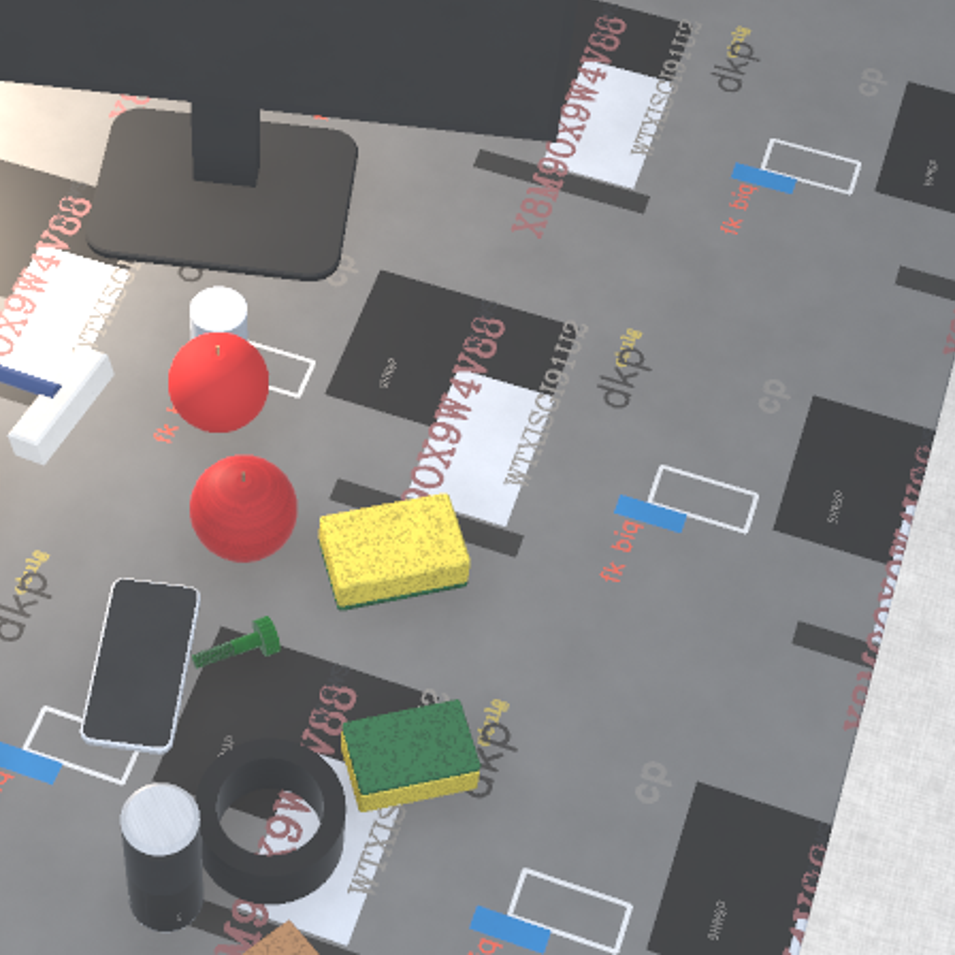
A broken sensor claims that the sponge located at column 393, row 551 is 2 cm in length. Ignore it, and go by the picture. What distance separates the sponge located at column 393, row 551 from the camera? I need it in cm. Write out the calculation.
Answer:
Real size ≈ 10.5 cm
Endpoints: (328, 564), (462, 538)
Apparent size = √((462 − 328)² + (564 − 538)²) = 136 px
Focal length ≈ 2390 px
Distance = focal length × real size / apparent size = 2390 × 10.5 / 136 = 184.5 cm
